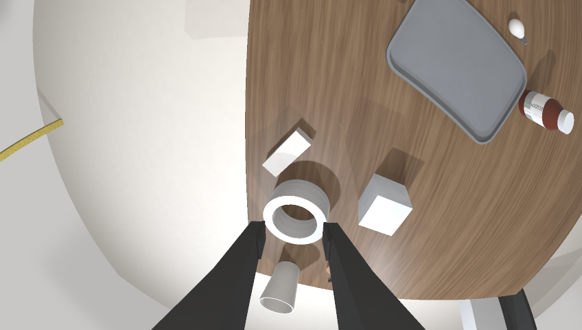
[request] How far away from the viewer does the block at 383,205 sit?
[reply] around 28.1 cm
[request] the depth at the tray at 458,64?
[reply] around 21.4 cm
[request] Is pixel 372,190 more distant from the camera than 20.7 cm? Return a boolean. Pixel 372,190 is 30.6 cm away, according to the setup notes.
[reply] true
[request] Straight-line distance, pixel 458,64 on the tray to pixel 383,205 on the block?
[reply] around 22.6 cm
